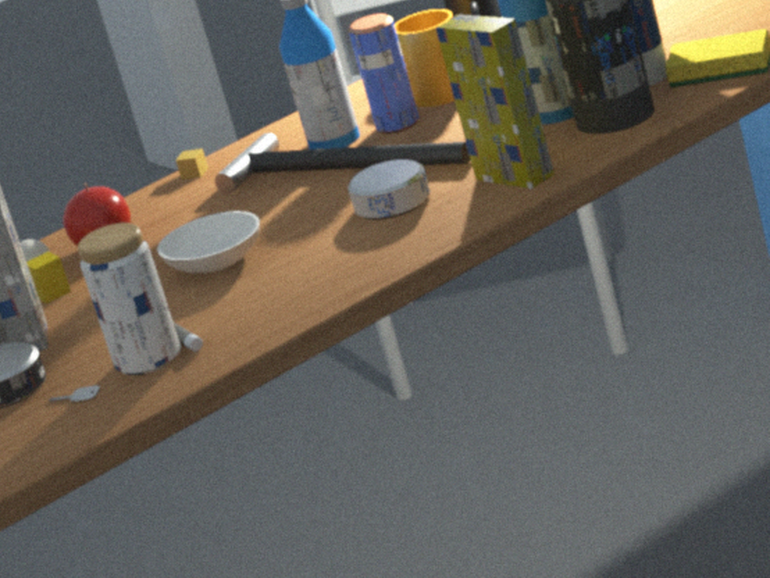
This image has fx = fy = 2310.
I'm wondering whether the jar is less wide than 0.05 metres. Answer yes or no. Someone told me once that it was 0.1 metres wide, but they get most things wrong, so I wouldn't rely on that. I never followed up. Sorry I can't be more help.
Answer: no
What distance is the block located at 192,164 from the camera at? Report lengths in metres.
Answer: 2.75 metres
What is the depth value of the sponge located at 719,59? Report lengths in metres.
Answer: 2.56 metres
